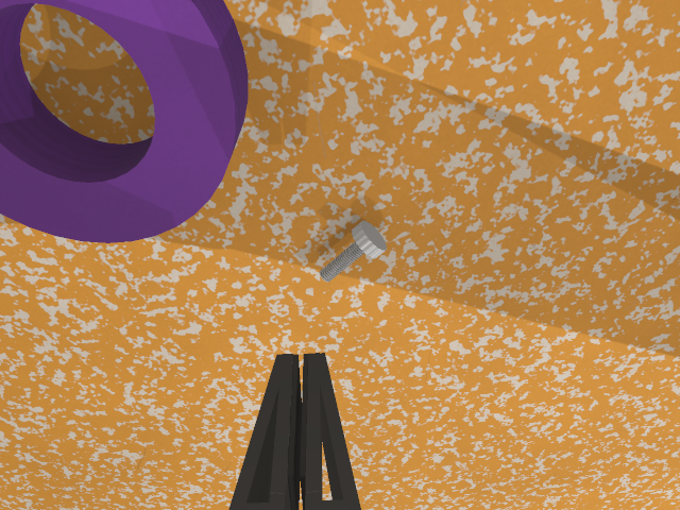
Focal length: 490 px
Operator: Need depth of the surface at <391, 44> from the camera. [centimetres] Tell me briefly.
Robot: 10.1cm.
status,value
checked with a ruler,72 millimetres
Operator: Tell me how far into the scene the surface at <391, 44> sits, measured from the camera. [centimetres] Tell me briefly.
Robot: It's 7.2cm, as stated.
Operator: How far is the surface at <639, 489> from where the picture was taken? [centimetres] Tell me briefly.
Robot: The depth is 15cm.
